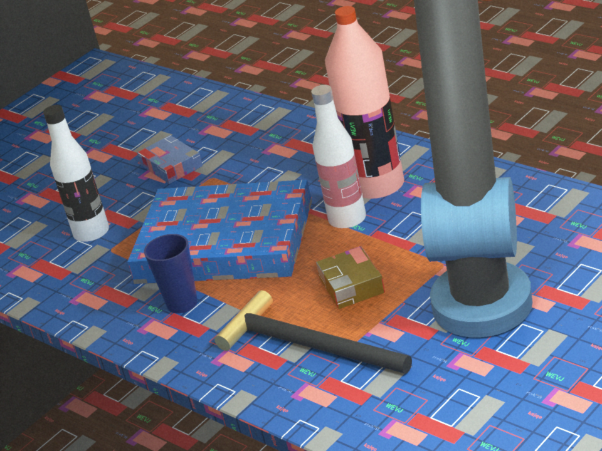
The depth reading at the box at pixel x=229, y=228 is 2.4 m.
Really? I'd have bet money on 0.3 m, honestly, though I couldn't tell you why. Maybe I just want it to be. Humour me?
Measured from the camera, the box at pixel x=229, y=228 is 2.4 m away.
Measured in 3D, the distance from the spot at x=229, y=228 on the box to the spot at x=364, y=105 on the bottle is 0.3 m.
